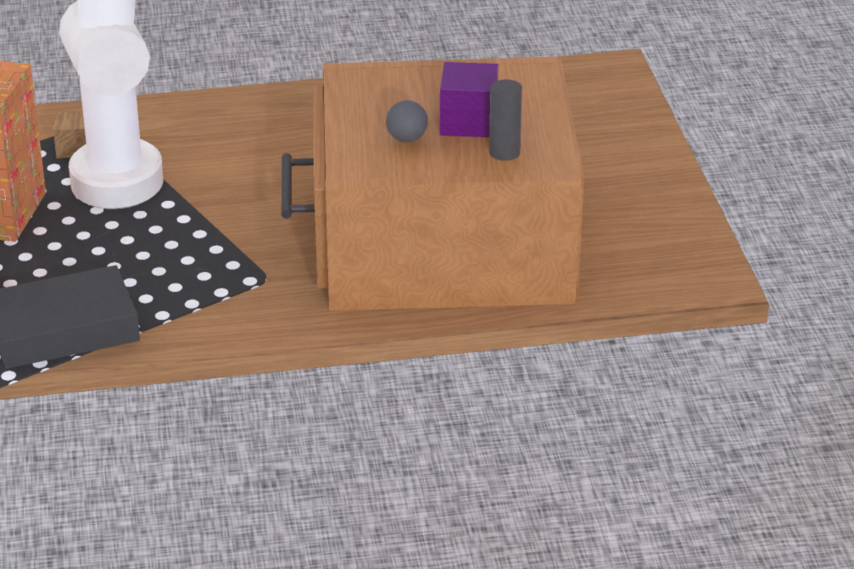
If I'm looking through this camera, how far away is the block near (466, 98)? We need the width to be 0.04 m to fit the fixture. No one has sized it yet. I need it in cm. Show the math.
True size ≈ 4.9 cm
Opposite edges: (440, 98), (490, 100)
Apparent size = √((490 - 440)² + (100 - 98)²) = 50 px
Focal length ≈ 2200 px
Depth = focal length · true size / apparent size = 2200 · 4.9 / 50 = 215.6 cm
